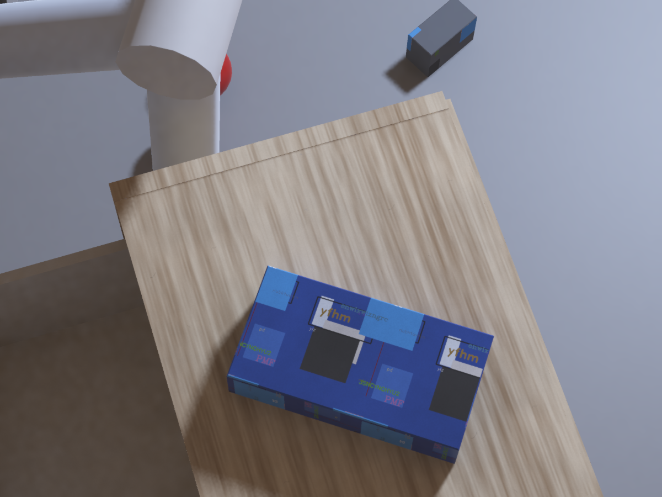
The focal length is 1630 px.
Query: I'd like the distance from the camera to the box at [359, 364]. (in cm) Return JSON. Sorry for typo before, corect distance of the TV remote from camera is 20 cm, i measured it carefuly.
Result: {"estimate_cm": 102.7}
